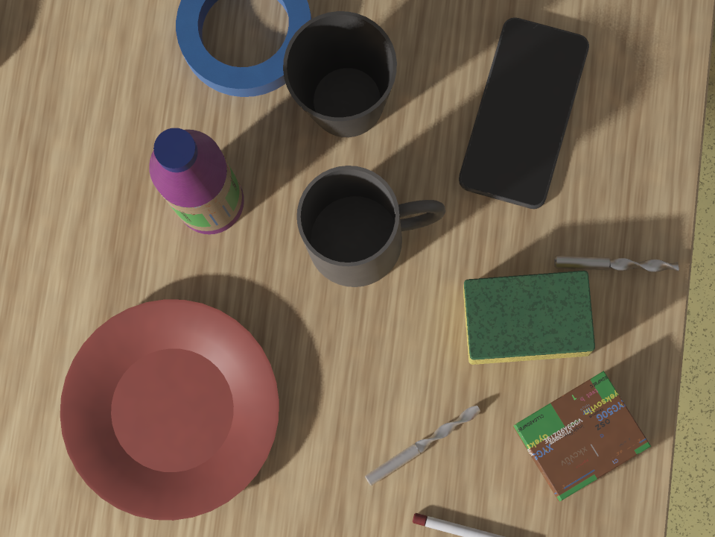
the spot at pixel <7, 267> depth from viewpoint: 1.3 metres
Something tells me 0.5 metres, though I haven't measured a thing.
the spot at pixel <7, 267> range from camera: 1.3 metres
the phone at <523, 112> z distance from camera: 1.3 metres
